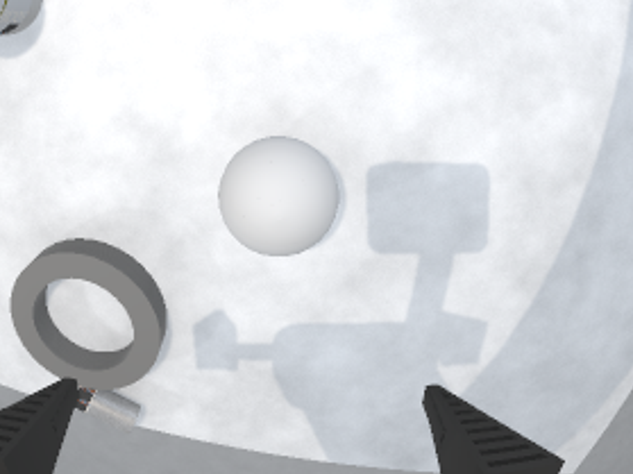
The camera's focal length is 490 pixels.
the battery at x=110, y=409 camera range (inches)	13.2
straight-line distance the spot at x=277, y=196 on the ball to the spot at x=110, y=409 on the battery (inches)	9
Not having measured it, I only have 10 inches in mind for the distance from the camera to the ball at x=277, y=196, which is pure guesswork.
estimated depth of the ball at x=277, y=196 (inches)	9.3
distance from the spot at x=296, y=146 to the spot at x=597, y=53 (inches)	8.7
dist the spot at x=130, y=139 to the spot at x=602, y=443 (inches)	80.4
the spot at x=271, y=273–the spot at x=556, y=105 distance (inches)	8.8
